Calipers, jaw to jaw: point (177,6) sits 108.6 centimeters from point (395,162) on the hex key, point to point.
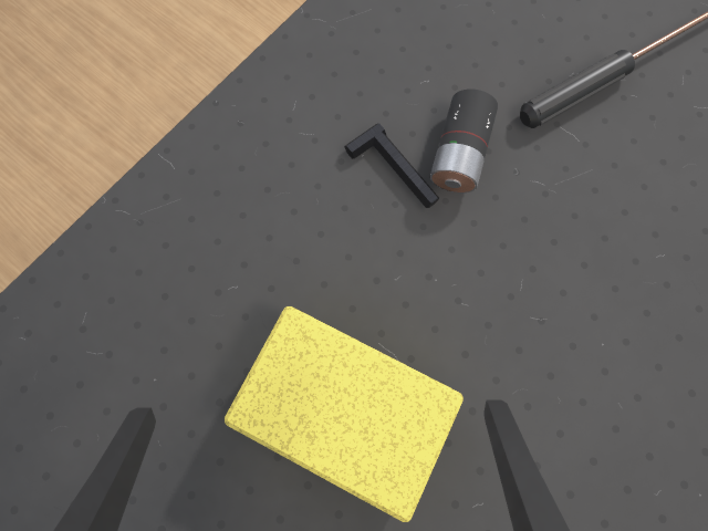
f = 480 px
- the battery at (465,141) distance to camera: 20.8 centimeters
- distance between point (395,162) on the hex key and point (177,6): 108.6 centimeters
